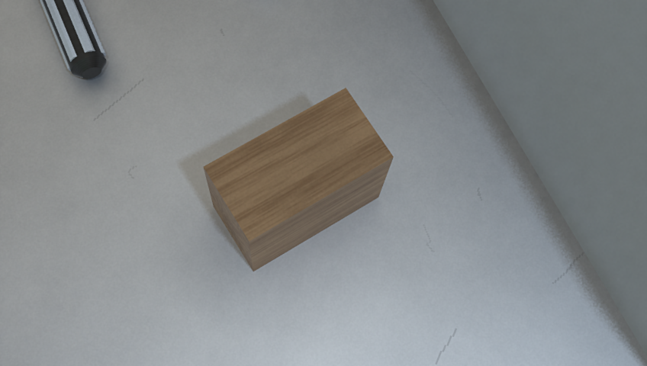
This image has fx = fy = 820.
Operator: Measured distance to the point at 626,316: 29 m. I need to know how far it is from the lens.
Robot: About 28.8 cm, going by the photo. Is 29 m a typo?
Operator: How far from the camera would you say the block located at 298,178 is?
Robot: 25.6 cm
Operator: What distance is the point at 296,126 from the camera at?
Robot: 26.1 cm
